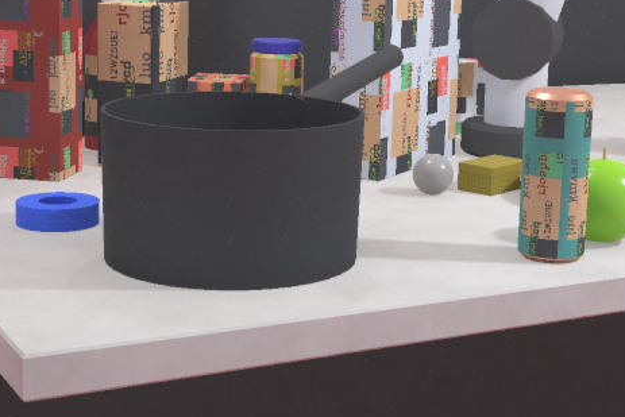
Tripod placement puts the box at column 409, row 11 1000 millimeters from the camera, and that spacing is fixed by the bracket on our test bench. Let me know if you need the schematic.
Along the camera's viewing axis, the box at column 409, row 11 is 1000 millimeters out.
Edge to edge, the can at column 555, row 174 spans 37 millimeters.
